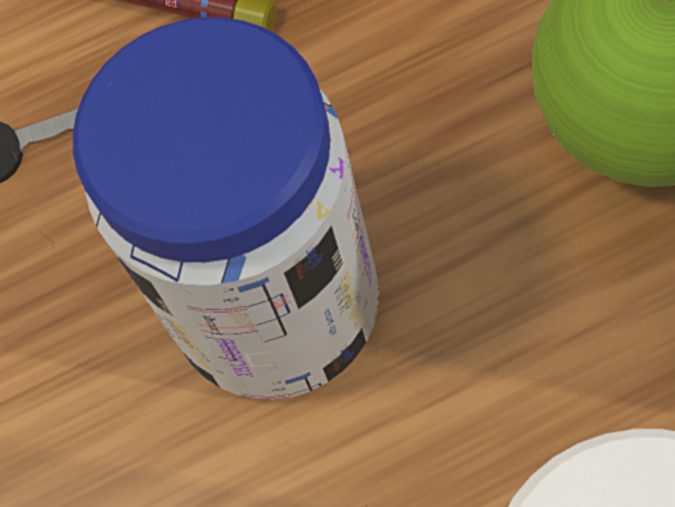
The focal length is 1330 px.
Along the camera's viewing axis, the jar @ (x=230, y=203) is 29 cm out.
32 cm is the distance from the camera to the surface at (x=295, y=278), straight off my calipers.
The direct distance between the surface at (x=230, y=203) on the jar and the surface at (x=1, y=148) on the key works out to 17 cm.
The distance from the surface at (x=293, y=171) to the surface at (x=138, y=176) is 4 cm.
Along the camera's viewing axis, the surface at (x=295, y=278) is 32 cm out.
